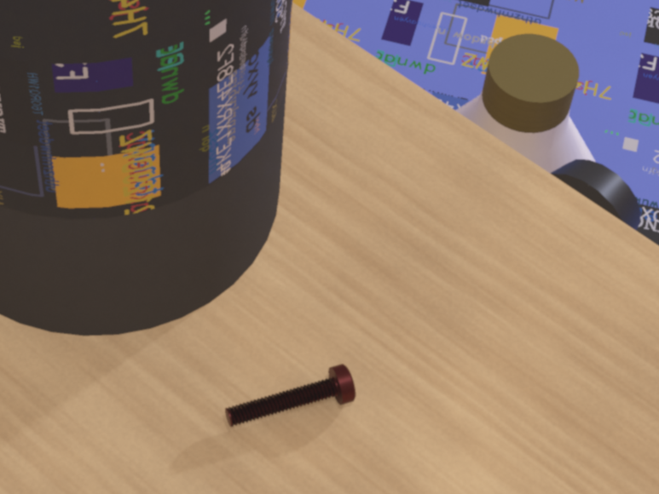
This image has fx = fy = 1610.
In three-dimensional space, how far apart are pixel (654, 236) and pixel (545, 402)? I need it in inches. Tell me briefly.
Straight-line distance, pixel (654, 236) to pixel (545, 402): 23 in.
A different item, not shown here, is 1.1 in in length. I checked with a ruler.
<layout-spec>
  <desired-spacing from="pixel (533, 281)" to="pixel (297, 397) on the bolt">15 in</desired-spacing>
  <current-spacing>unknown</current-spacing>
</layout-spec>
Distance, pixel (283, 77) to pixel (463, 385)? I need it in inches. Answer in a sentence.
A string stretched from pixel (283, 77) to pixel (463, 385) would measure 2.8 in.
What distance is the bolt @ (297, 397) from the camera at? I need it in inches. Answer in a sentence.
The bolt @ (297, 397) is at a depth of 12.1 in.
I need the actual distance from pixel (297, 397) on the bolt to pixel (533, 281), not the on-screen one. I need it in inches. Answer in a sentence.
Taking depth into account, pixel (297, 397) on the bolt and pixel (533, 281) are 2.3 in apart.
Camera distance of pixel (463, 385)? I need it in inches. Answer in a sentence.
Seen from the camera, pixel (463, 385) lies at a depth of 12.5 in.
